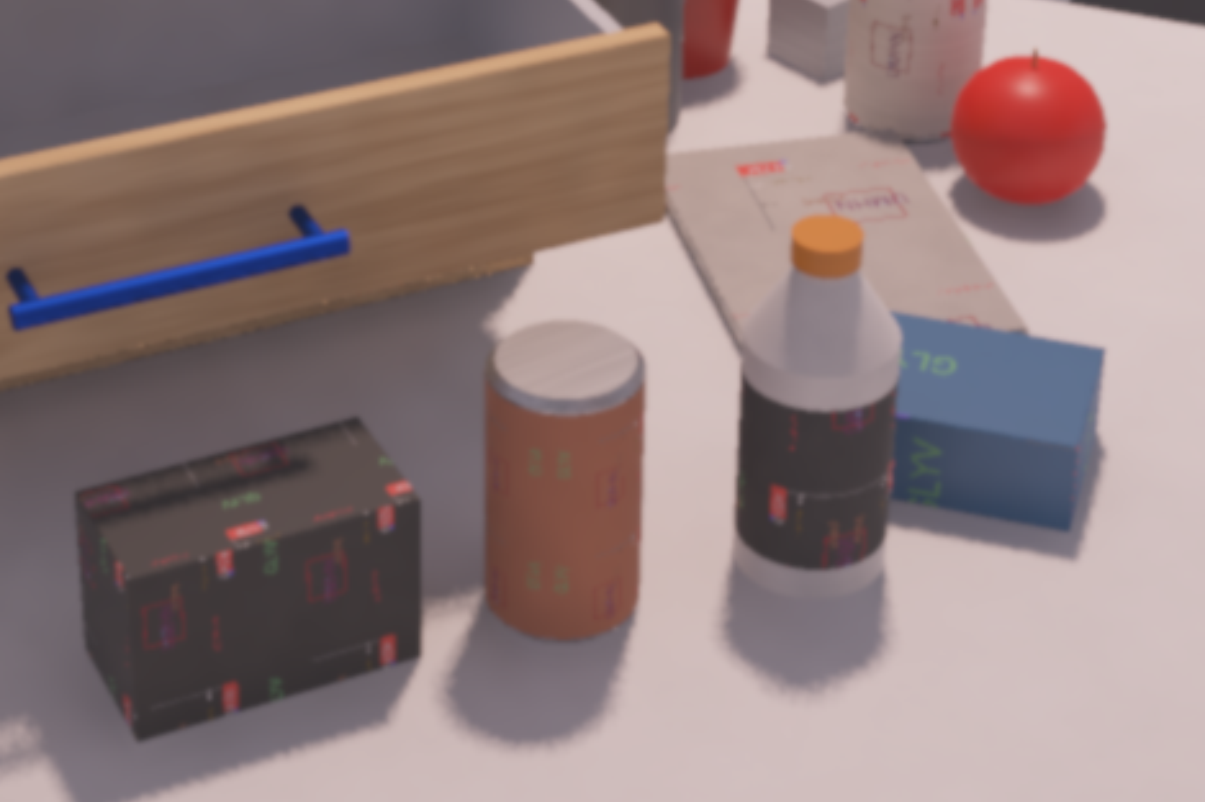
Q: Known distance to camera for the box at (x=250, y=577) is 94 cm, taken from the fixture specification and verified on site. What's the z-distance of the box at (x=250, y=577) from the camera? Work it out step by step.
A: Depth = 94.0 cm (given)
So the depth is 94.0 cm.
